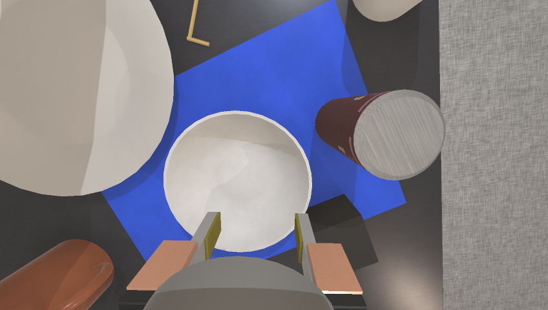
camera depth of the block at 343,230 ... 224 mm
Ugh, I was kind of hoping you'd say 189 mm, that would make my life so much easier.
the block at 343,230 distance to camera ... 224 mm
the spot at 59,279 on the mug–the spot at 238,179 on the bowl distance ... 212 mm
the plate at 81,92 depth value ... 247 mm
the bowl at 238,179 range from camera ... 268 mm
